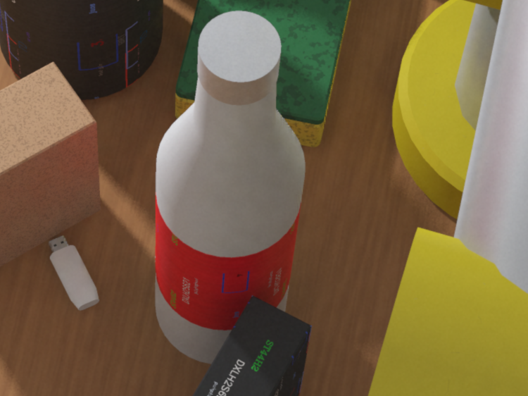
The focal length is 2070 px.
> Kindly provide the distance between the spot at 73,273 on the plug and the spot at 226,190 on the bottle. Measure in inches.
6.7
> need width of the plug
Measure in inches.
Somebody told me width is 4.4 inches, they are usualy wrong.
0.5
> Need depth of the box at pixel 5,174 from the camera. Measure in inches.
35
